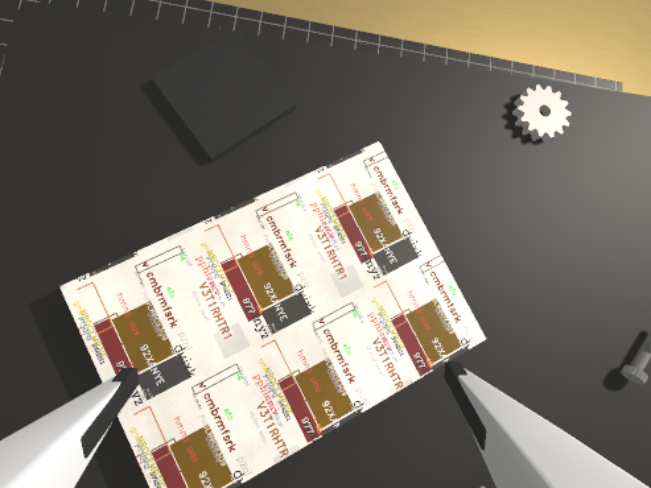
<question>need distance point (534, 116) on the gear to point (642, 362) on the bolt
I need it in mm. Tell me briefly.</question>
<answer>Roughly 192 mm.</answer>
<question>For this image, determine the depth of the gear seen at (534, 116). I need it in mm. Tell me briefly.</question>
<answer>About 311 mm from the camera.</answer>
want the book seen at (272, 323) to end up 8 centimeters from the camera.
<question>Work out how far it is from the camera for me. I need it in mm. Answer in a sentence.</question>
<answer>The camera is 250 mm from the book seen at (272, 323).</answer>
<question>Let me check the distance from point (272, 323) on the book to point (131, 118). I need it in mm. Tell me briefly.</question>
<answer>Around 171 mm.</answer>
